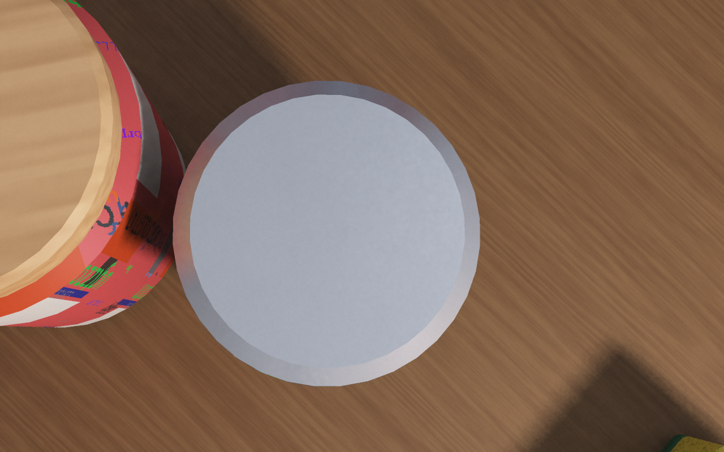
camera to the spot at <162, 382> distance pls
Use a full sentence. The distance between the lens and the spot at <162, 382> is 333 millimeters.
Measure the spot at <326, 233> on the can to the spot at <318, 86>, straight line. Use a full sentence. The direct distance between the spot at <326, 233> on the can and the spot at <318, 86> works out to 32 millimeters.
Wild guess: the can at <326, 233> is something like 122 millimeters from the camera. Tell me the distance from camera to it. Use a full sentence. The camera sees the can at <326, 233> at a depth of 219 millimeters.
